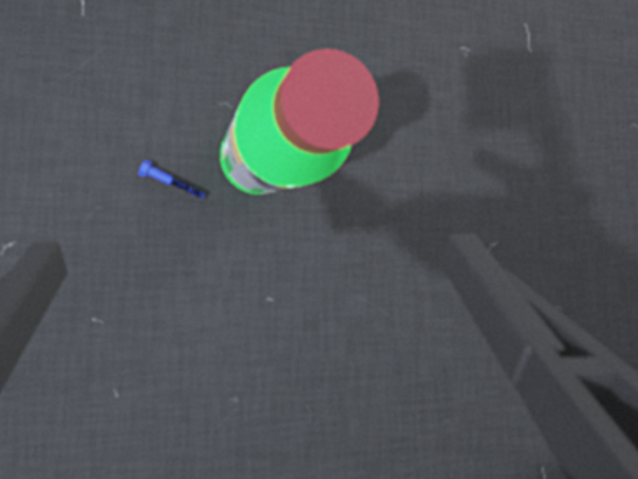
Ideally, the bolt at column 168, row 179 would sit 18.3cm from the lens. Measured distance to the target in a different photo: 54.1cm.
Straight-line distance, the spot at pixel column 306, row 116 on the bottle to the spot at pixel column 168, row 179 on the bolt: 13.4cm.
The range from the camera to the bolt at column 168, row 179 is 22.8cm.
